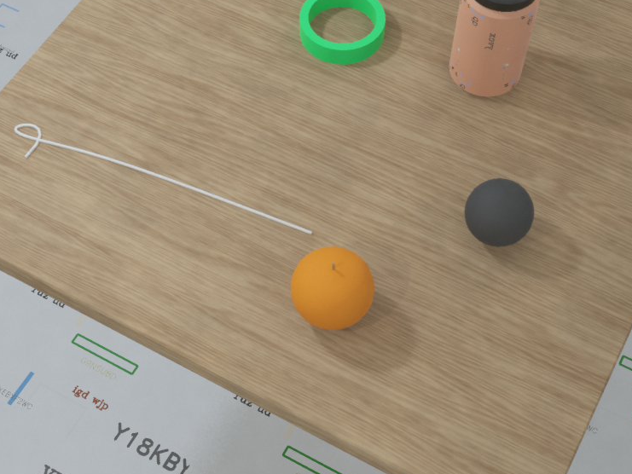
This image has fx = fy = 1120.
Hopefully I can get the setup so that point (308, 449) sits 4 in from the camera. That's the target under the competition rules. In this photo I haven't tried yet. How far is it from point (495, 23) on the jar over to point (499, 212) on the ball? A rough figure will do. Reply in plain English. About 8 in apart.
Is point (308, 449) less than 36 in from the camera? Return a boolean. False
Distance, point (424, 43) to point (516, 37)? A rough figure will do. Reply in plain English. Around 6 in.
